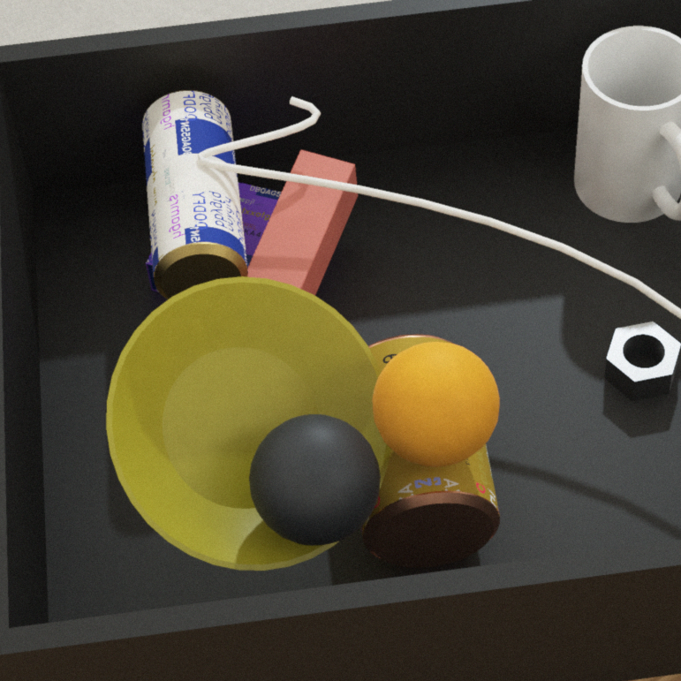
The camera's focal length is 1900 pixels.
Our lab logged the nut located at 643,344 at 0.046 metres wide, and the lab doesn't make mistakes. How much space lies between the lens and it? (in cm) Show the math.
Physical span: about 4.6 cm (as stated)
Edge pixels: (608, 351), (674, 370)
Apparent span = sqrt((674 - 608)^2 + (370 - 351)^2) = 69 px
Distance = focal length * physical span / apparent span = 1900 * 4.6 / 69 = 126.7 cm
